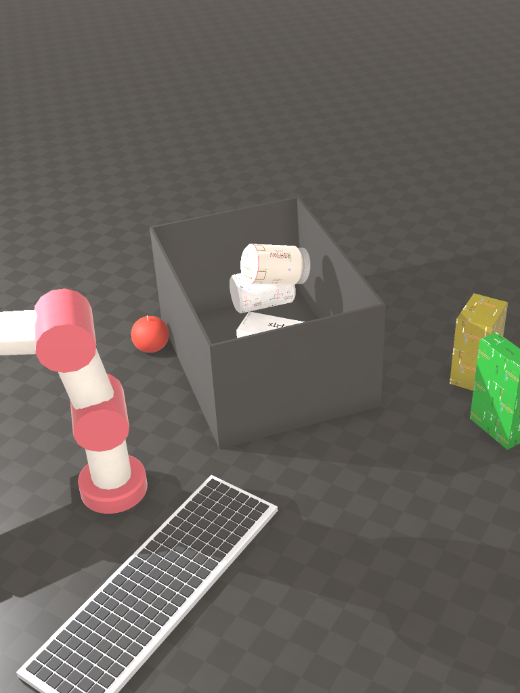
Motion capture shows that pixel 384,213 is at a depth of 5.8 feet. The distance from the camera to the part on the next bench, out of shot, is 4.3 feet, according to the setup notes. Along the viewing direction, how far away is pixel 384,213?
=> That's given as 5.8 feet.
